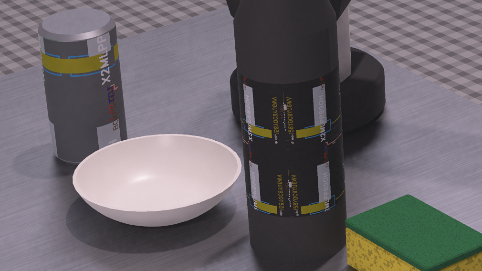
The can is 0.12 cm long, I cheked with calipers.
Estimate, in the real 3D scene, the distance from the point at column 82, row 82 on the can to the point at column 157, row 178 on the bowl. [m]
0.1 metres.

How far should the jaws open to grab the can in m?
0.06 metres.

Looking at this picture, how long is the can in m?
0.12 cm can't be right. It looks like about 0.12 metres.

